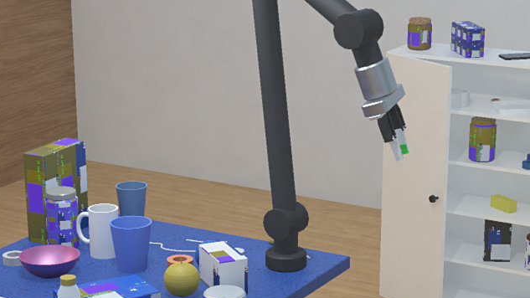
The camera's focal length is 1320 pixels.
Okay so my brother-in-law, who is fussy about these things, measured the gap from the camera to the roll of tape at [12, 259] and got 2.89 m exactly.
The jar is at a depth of 2.95 m.
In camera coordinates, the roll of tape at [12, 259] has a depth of 2.89 m.
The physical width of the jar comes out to 0.07 m.
